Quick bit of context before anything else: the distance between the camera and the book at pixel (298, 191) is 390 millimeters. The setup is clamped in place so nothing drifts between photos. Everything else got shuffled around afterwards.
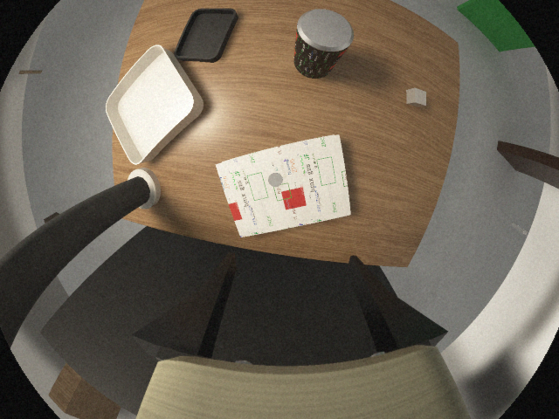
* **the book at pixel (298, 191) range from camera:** 390 millimeters
